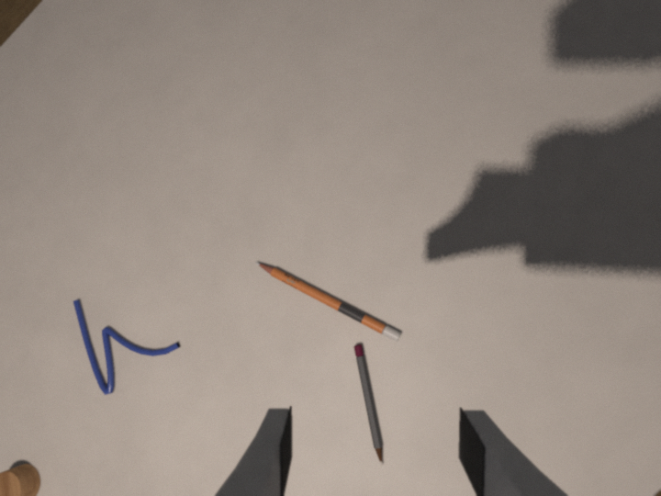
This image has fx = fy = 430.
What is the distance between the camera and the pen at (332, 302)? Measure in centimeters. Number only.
36.7
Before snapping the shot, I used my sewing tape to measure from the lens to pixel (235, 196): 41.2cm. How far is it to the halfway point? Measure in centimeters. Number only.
20.6
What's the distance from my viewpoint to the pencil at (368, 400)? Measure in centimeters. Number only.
34.9
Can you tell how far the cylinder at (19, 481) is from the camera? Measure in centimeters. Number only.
39.1
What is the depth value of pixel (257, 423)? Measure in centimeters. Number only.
37.3
